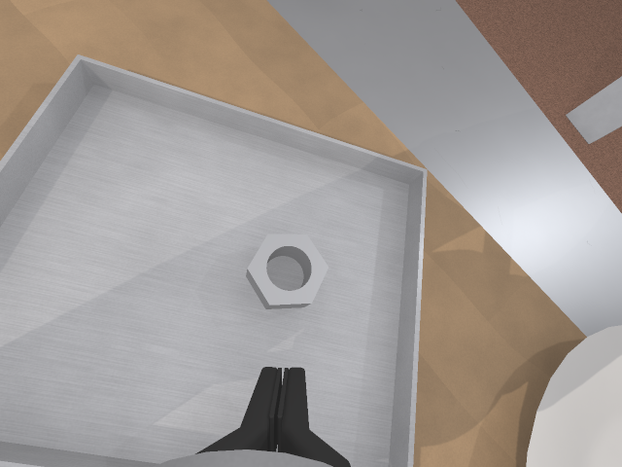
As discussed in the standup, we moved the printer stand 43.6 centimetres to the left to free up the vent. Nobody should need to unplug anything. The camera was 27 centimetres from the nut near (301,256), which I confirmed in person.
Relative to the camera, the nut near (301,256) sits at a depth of 27 centimetres.
